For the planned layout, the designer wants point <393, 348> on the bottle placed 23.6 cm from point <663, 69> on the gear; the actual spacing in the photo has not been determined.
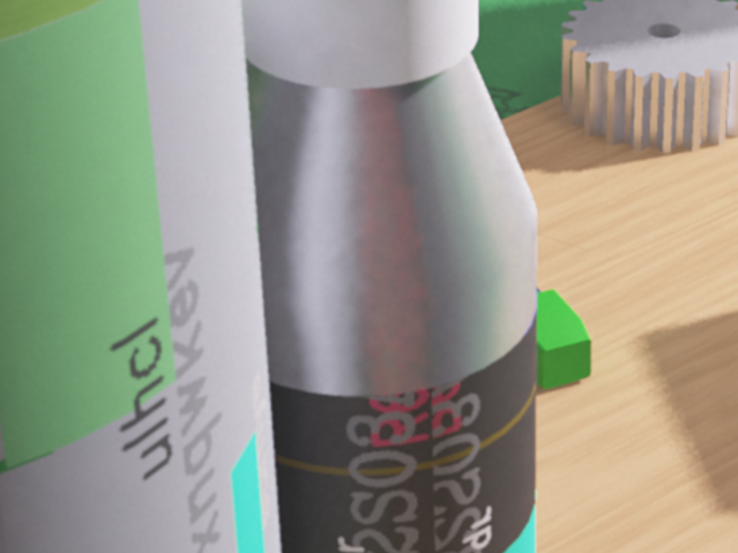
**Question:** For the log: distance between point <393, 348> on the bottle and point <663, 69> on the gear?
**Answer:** about 22 cm

